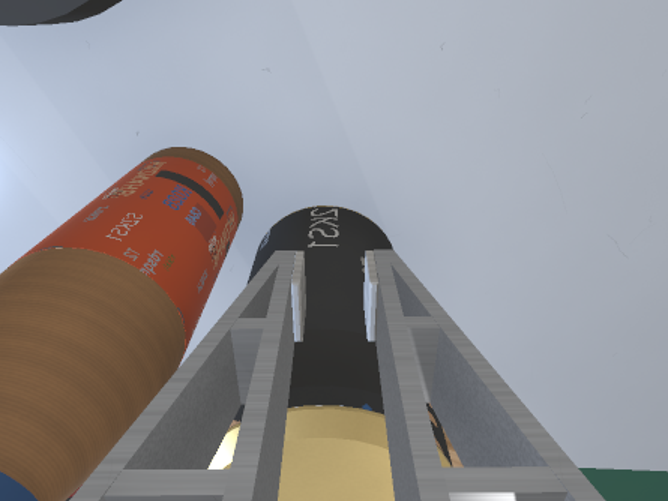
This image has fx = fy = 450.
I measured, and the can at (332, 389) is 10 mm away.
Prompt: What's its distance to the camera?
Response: 10 mm can't be right. It looks like about 10 cm.

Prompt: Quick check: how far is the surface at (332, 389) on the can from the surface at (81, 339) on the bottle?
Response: About 5.2 cm apart.

